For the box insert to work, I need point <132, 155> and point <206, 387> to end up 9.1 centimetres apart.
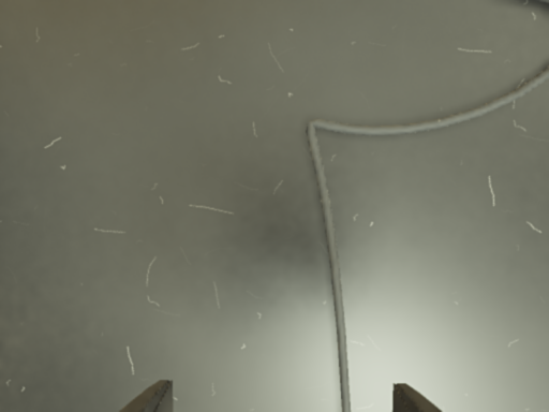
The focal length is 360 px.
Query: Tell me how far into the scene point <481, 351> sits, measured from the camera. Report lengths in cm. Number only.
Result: 16.3
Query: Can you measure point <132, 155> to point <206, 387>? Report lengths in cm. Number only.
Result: 11.3
